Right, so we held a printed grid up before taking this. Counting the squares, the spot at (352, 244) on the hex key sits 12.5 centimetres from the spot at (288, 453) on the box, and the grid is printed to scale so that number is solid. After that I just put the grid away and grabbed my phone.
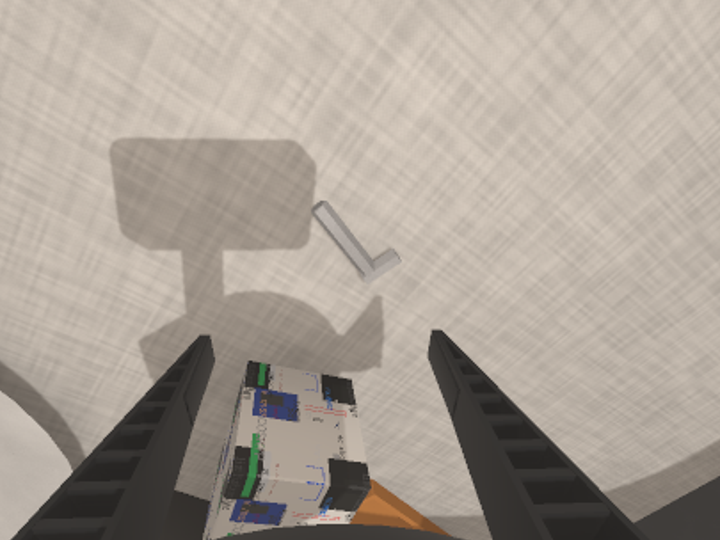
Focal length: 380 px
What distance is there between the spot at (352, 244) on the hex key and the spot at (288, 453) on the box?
12.5 centimetres
